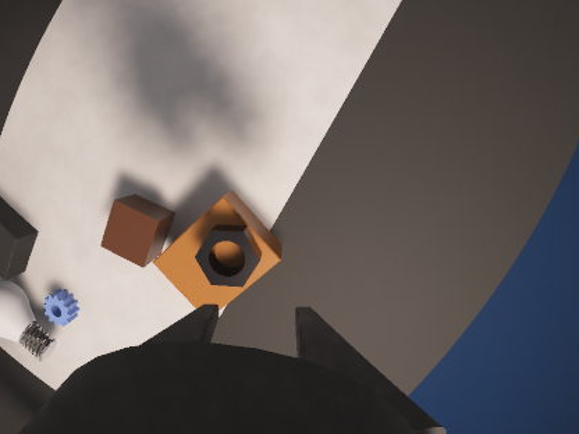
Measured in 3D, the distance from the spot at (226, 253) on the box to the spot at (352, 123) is 12 cm.
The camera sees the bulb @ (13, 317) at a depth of 22 cm.
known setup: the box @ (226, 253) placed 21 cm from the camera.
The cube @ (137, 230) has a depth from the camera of 21 cm.
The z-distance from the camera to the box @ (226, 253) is 21 cm.
